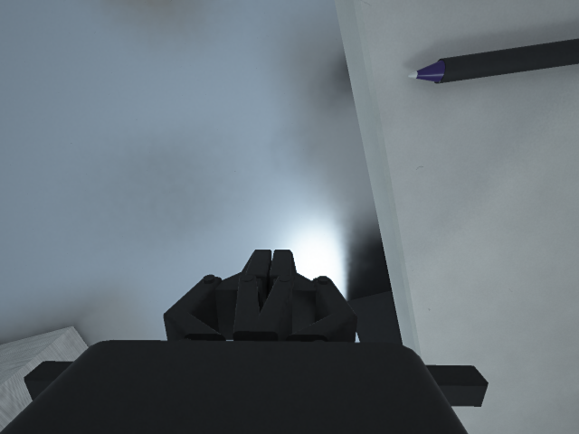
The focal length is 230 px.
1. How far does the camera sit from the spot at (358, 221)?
About 772 mm.
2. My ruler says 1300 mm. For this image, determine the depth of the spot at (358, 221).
1300 mm.
